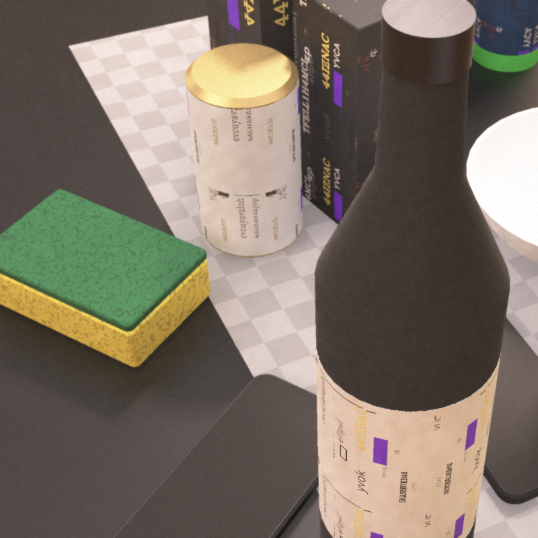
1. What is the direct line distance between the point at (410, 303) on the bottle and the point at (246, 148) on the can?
Around 27.7cm.
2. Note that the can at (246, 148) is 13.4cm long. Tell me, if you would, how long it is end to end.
13.4cm.
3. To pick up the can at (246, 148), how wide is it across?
6.4cm wide.
